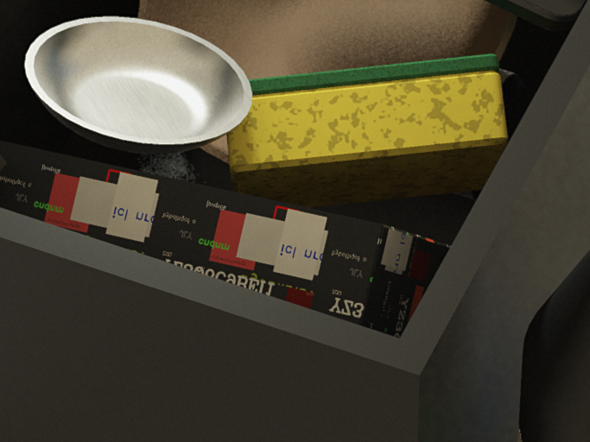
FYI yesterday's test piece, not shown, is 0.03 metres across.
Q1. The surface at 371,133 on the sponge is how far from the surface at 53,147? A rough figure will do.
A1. 0.2 metres

